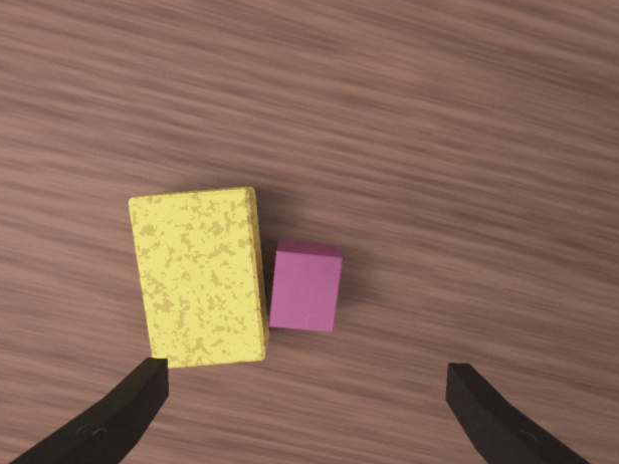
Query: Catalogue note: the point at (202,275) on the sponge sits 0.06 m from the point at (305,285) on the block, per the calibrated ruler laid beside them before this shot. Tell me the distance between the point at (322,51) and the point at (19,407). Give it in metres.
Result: Around 0.324m
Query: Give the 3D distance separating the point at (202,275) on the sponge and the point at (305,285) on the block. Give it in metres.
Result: 0.06m
